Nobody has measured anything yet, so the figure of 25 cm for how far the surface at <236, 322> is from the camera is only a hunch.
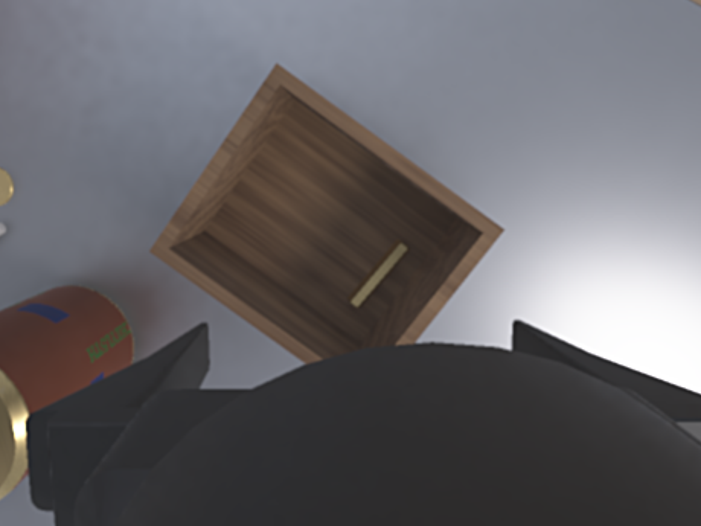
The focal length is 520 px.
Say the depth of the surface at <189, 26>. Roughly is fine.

28 cm

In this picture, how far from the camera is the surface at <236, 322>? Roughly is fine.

31 cm

